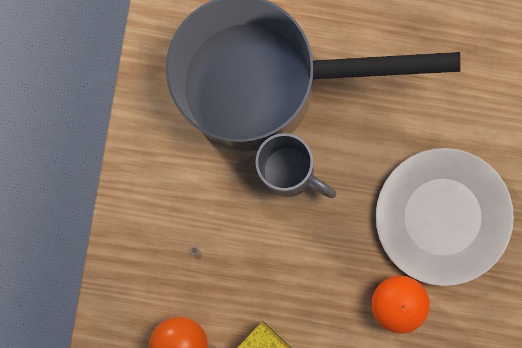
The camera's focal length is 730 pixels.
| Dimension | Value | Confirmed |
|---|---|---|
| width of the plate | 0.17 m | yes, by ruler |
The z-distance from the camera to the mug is 0.916 m.
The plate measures 0.17 m across.
